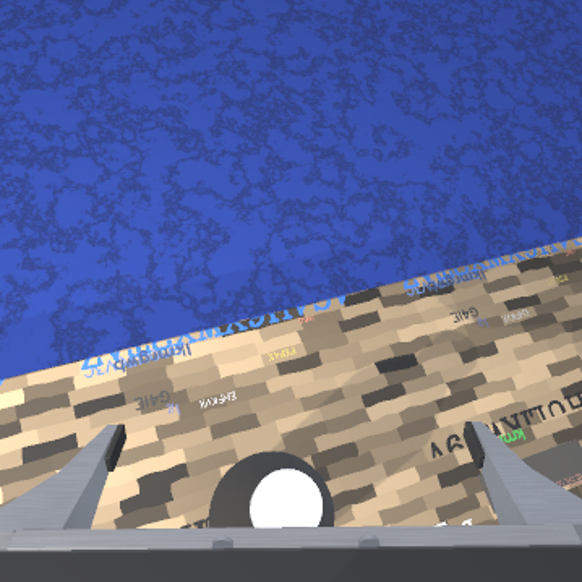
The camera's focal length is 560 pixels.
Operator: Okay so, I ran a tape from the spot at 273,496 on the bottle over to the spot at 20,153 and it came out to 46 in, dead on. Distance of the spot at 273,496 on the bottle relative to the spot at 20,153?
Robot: 46 in.
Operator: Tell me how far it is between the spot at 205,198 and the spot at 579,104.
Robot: About 41 in.
